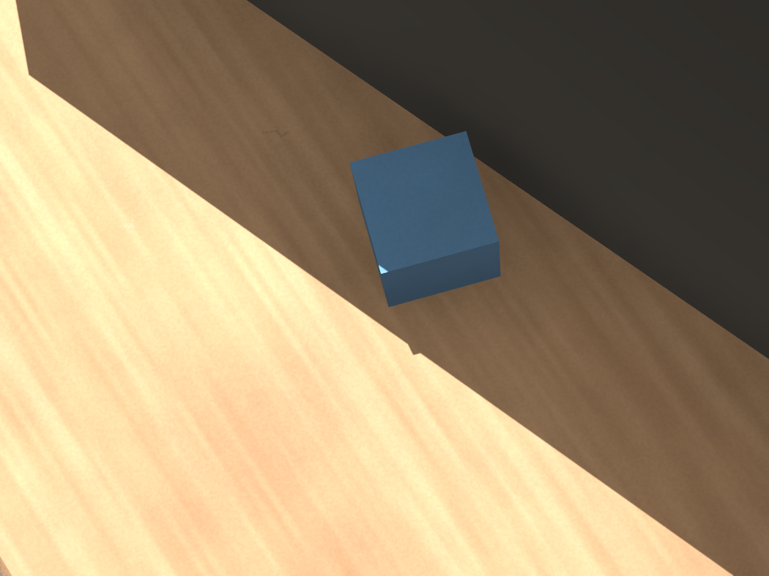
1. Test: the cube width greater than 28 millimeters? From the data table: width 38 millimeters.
yes
